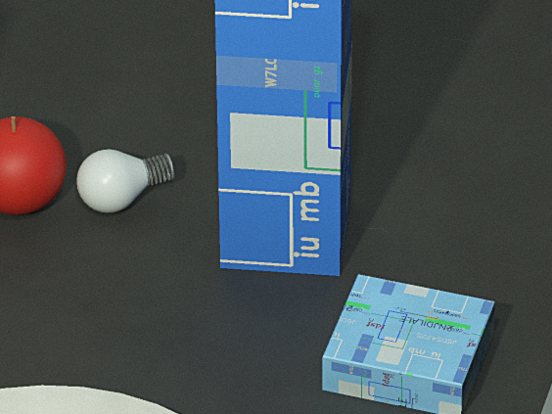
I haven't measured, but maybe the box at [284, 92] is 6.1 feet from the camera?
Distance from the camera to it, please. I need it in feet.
7.7 feet
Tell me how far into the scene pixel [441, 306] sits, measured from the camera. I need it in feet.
7.8 feet
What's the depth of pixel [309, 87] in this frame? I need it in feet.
7.6 feet
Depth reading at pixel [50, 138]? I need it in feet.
8 feet
